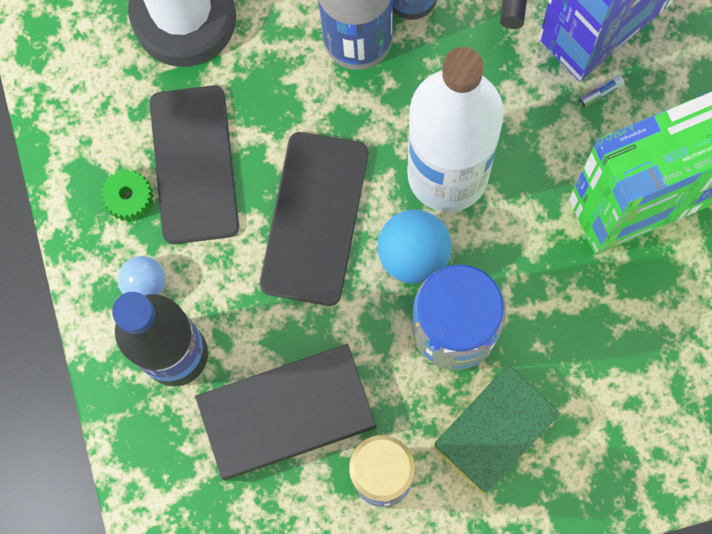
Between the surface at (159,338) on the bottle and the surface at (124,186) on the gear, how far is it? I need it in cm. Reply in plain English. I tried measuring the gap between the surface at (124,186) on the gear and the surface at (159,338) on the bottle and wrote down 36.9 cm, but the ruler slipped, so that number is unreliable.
Measured point to point, the surface at (124,186) on the gear and the surface at (159,338) on the bottle are 23.3 cm apart.
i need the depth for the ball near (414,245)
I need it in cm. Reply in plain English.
Relative to the camera, the ball near (414,245) sits at a depth of 131.5 cm.
